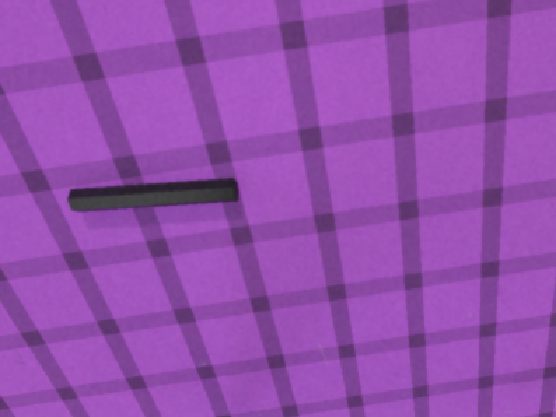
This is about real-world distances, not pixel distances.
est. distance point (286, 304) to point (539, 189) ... 7 centimeters
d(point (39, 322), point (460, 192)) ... 11 centimeters
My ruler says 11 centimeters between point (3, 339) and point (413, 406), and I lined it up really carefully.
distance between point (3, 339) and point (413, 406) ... 11 centimeters
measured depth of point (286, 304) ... 11 centimeters
